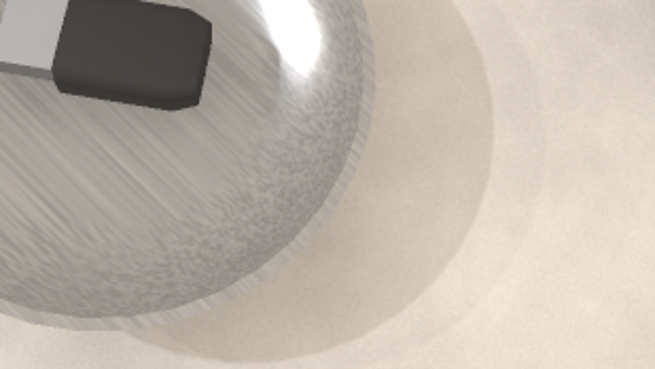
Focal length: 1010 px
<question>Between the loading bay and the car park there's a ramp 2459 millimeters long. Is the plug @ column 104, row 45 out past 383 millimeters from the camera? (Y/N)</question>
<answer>N</answer>
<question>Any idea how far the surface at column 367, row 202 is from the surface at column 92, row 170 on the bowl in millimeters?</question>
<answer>71 millimeters</answer>
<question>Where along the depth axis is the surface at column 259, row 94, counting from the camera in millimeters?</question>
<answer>265 millimeters</answer>
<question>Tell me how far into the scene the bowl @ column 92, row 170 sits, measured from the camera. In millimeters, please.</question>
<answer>257 millimeters</answer>
